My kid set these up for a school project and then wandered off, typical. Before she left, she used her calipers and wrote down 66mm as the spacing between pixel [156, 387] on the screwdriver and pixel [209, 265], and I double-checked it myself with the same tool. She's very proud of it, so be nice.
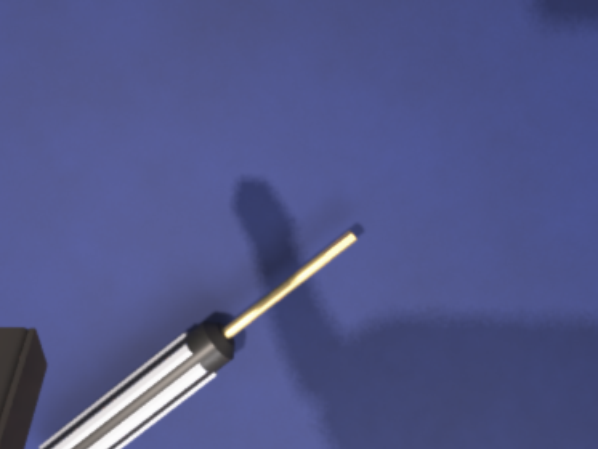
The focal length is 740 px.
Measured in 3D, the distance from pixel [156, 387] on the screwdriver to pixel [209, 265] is 66mm.
